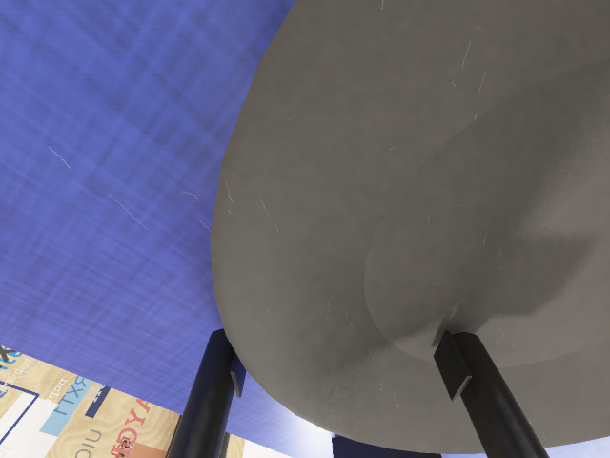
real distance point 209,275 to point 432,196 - 0.08 m
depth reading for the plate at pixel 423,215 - 0.081 m
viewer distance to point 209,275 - 0.098 m
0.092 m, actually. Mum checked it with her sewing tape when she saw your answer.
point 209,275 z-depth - 0.092 m
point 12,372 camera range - 0.313 m
